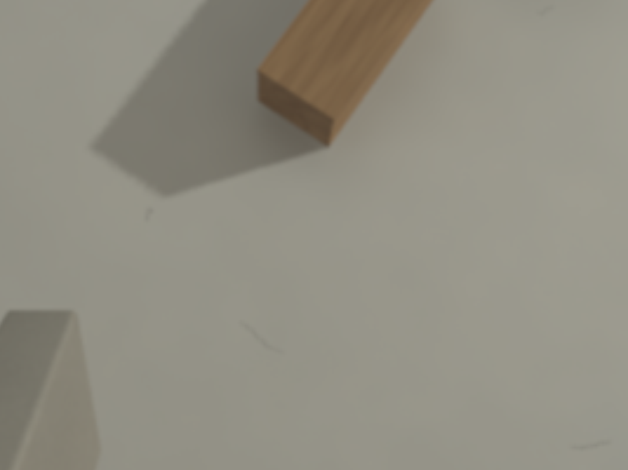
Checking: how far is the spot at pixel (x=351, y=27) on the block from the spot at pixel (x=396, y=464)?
111 mm
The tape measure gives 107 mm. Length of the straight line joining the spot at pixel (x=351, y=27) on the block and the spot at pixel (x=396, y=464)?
107 mm
